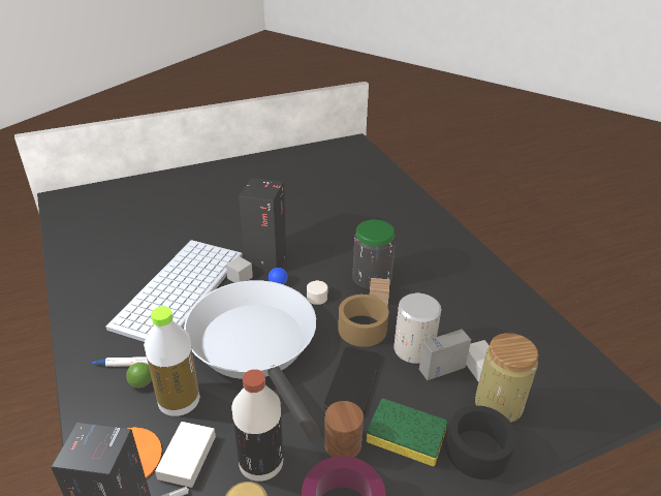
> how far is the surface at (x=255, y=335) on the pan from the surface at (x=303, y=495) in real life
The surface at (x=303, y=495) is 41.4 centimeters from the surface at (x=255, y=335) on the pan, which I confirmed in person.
41.4 centimeters
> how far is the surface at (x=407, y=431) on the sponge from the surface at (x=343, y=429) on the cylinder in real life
~12.7 centimeters
